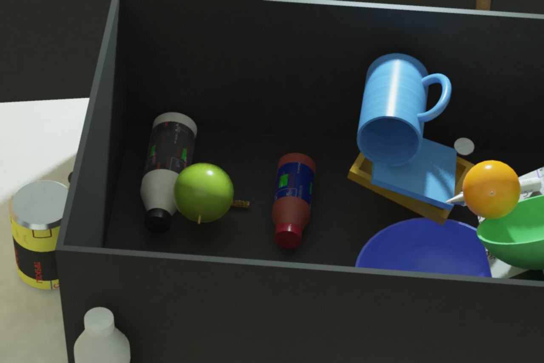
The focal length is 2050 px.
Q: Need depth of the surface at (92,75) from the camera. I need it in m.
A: 3.89m
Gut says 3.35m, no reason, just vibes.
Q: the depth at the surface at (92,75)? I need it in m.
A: 3.89m
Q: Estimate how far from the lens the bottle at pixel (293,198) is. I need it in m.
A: 2.35m
